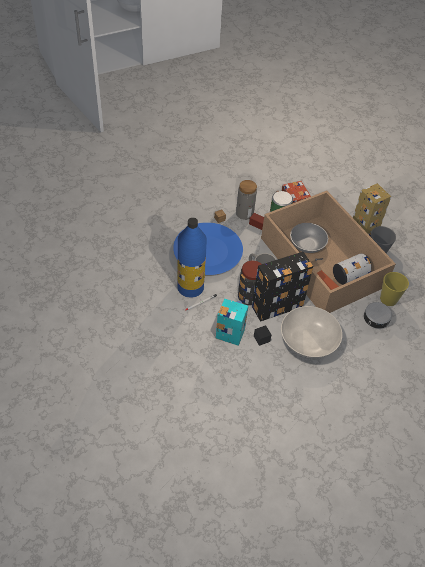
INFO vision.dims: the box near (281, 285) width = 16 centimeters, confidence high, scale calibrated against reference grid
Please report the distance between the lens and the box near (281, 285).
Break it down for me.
Actual size = 16.0 cm (from the question)
Opposite edges: (253, 295), (310, 276)
Size in pixels = sqrt((310 - 253)^2 + (295 - 276)^2) = 60 px
Focal length ≈ 660 px
Distance = focal length * actual size / size in pixels = 660 * 16.0 / 60 = 176.0 cm
